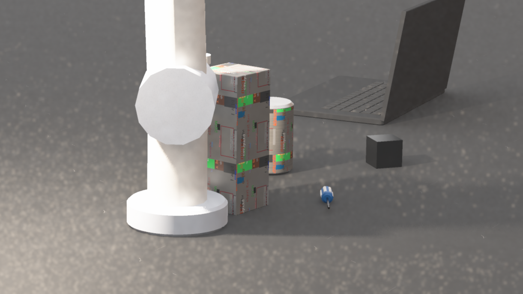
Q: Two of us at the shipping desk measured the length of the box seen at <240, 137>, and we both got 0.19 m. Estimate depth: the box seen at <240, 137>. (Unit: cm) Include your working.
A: Real size = 19.0 cm (from the question)
Endpoints: (237, 214), (239, 64)
Size in pixels = √((239 - 237)² + (214 - 64)²) = 150 px
Focal length ≈ 1890 px
Distance from the camera = focal length · real size / size in pixels = 1890 · 19.0 / 150 = 239.4 cm
